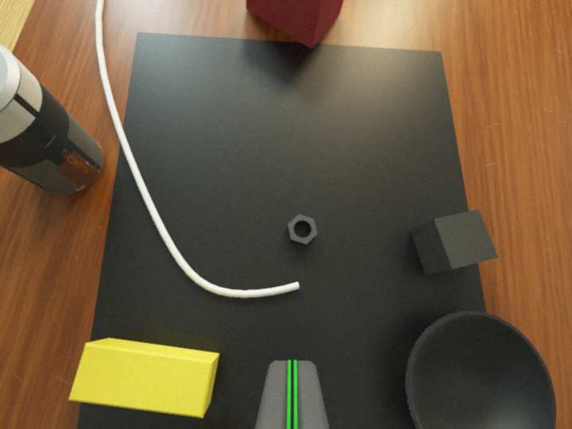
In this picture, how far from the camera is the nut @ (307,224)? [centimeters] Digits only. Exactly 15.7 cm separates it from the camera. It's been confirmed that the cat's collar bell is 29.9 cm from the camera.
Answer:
15.7
